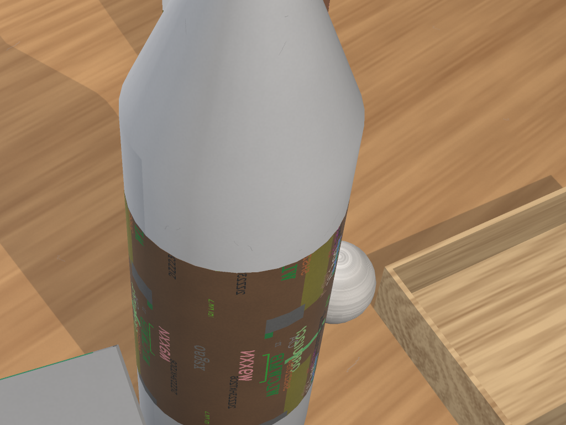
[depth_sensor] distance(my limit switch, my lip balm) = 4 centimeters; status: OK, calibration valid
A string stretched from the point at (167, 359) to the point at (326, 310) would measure 6.2 centimeters.
